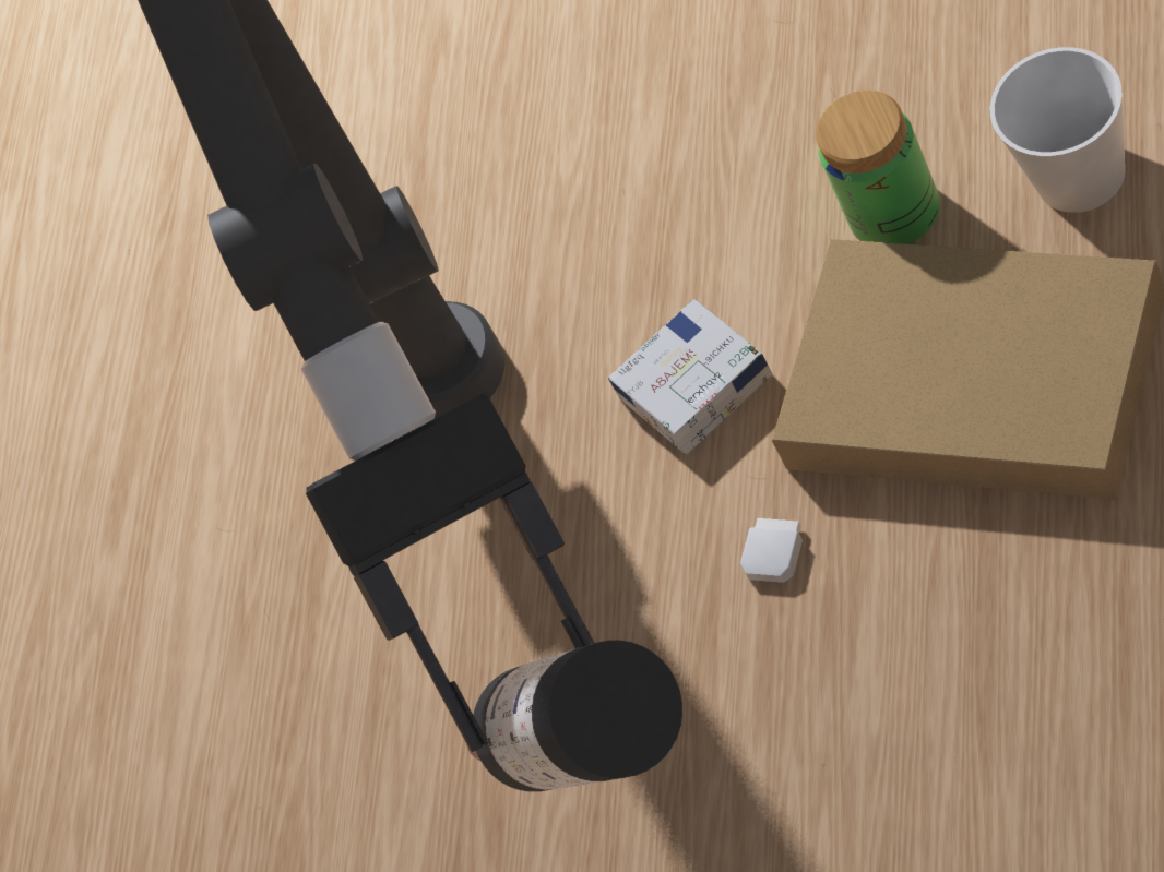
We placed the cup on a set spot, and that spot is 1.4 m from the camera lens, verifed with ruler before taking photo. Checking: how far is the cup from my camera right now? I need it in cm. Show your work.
Depth ≈ 140.0 cm (as stated)
So the depth is 140.0 cm.
